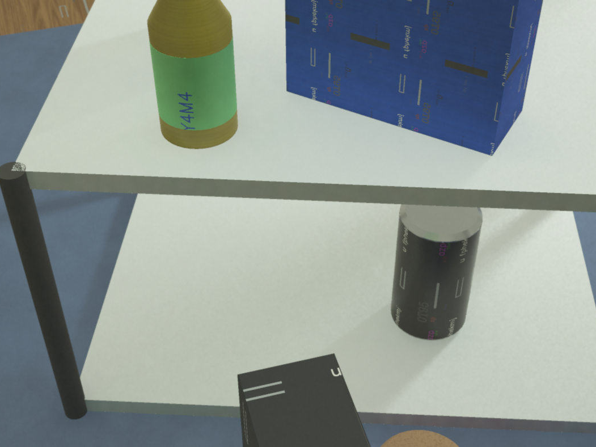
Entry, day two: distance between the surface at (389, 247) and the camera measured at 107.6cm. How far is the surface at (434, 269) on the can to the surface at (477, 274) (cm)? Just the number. 16.7
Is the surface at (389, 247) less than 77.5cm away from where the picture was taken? no
